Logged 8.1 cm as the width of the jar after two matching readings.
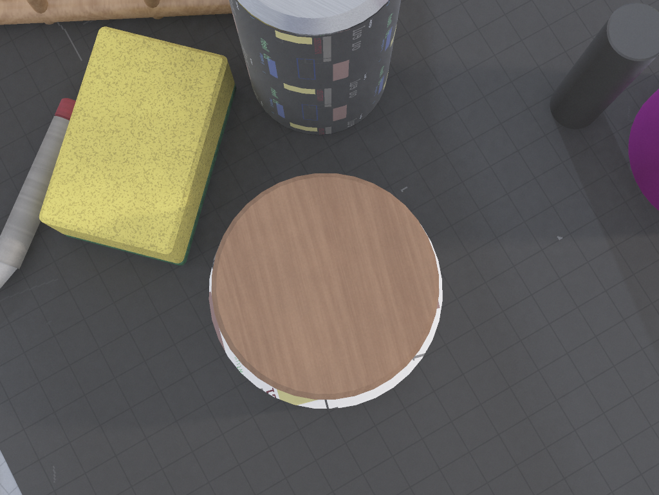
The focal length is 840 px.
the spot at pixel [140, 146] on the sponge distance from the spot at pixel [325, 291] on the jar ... 12 cm
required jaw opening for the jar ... 8.1 cm
